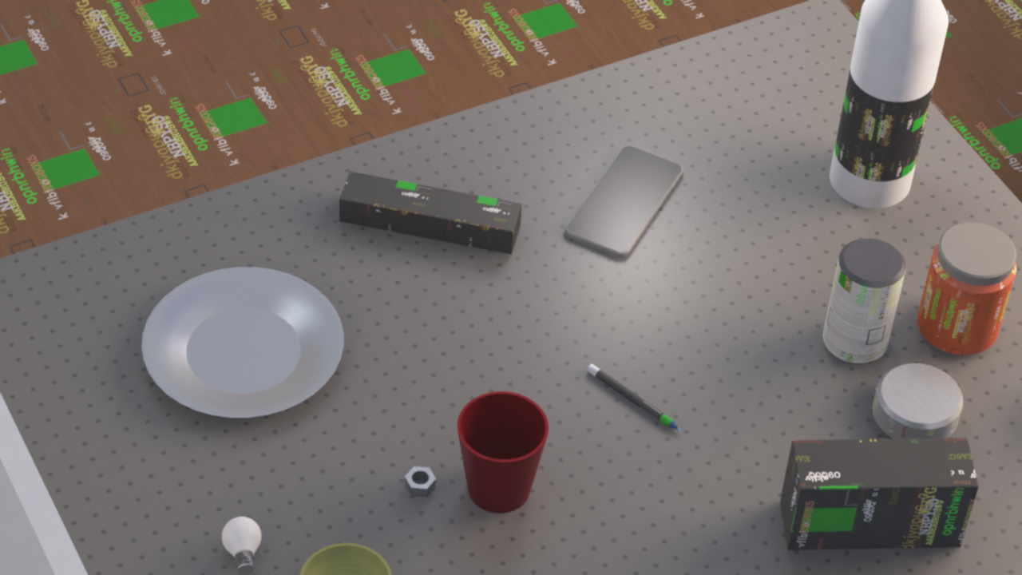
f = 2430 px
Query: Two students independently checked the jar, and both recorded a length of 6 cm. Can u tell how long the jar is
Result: 6 cm.
